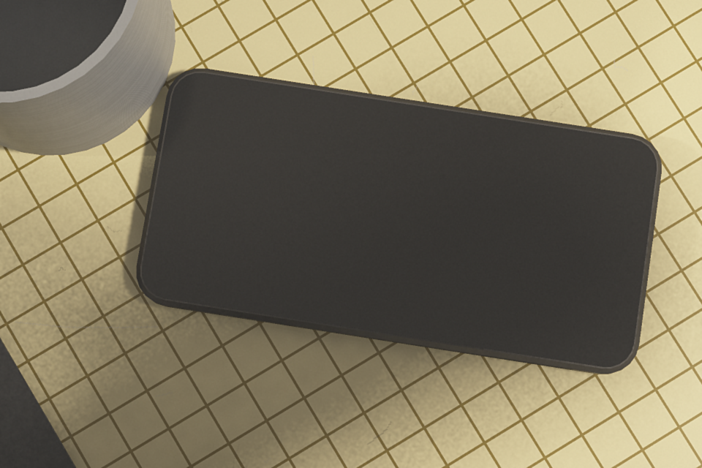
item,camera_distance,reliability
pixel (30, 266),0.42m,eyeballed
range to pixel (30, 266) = 0.479m
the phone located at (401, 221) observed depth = 0.474m
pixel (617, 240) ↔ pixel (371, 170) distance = 0.08m
